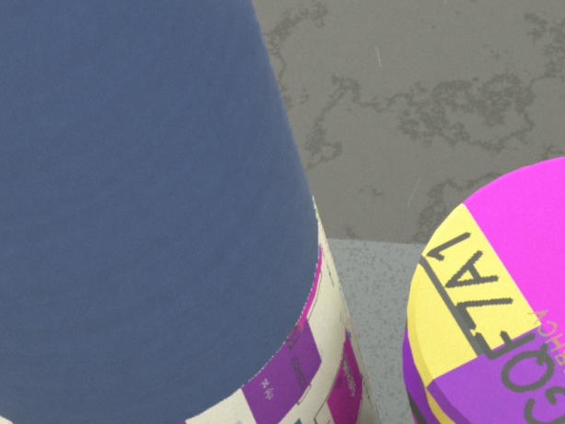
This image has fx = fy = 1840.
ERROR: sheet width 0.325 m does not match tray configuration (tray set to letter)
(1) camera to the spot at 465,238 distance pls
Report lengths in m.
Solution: 0.409
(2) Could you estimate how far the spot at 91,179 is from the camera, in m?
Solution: 0.313
